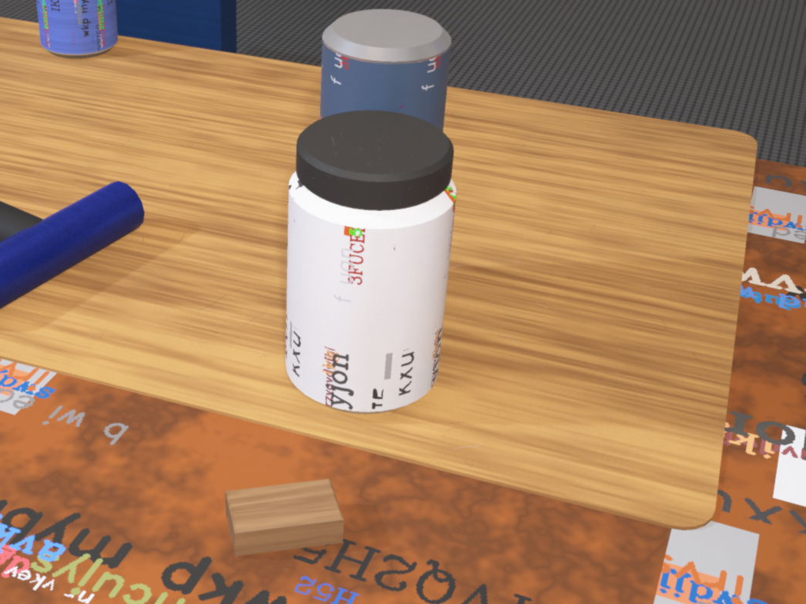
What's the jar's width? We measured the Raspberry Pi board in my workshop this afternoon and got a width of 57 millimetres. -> about 63 millimetres
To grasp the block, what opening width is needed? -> about 24 millimetres
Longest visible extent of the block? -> about 41 millimetres
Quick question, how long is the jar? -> about 121 millimetres
